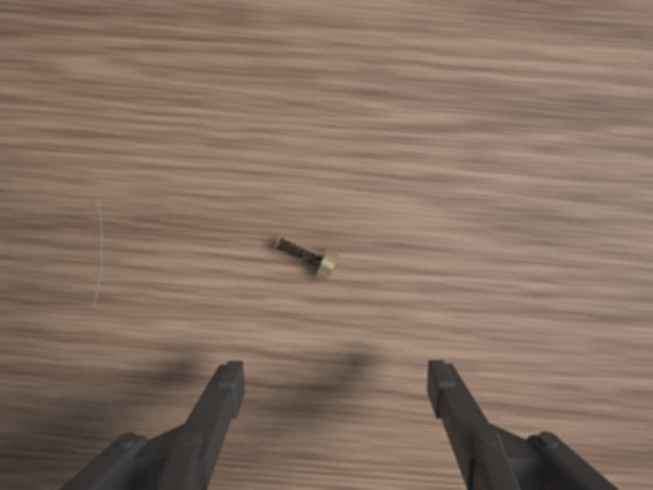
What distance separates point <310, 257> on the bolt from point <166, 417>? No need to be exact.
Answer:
The vector from point <310, 257> on the bolt to point <166, 417> has a length of 9 cm.
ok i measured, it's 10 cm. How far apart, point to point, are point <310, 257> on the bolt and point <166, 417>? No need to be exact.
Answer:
Taking depth into account, point <310, 257> on the bolt and point <166, 417> are 10 cm apart.
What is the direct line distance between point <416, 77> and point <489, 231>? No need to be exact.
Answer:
Measured point to point, point <416, 77> and point <489, 231> are 8 cm apart.
